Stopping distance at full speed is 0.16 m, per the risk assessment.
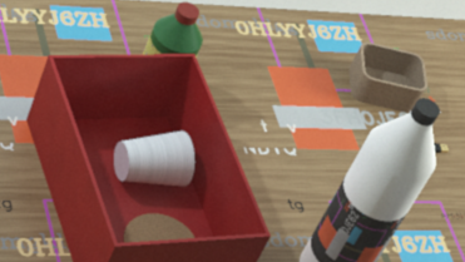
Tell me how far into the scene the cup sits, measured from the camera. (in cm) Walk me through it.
Real span: about 10.0 cm
Endpoints: (114, 159), (193, 159)
Span in pixels = 193 - 114 = 79 px
Focal length: about 1620 px
Distance = focal length * real span / span in pixels = 1620 * 10.0 / 79 = 205.1 cm
